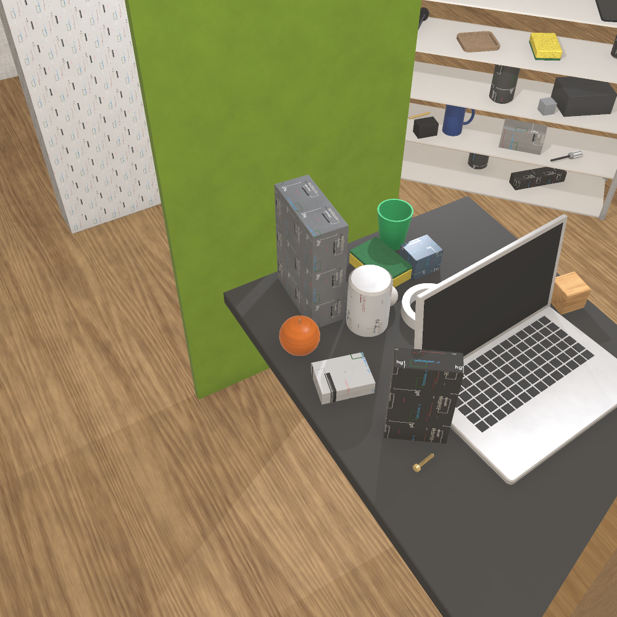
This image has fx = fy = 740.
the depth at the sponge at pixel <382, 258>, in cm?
Roughly 137.8 centimeters.

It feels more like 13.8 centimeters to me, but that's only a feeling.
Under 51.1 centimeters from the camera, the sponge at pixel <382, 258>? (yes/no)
No.

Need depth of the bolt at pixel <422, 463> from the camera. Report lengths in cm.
Its depth is about 111 centimeters.

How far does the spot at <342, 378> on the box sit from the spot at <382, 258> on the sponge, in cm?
They're about 28.9 centimeters apart.

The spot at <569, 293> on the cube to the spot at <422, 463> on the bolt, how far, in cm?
Estimated: 42.7 centimeters.

